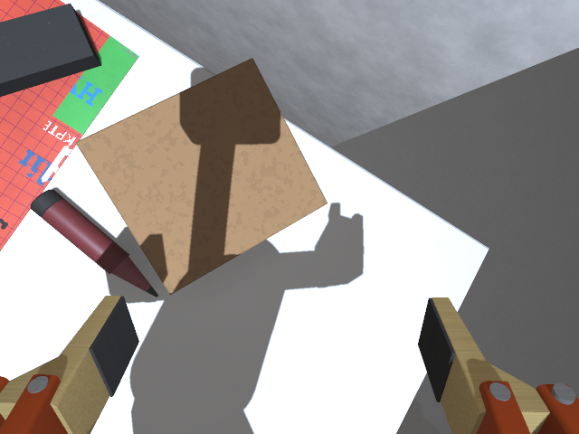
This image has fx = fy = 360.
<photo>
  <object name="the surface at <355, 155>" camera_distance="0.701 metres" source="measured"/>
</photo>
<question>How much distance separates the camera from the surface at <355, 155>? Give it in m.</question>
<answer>0.701 metres</answer>
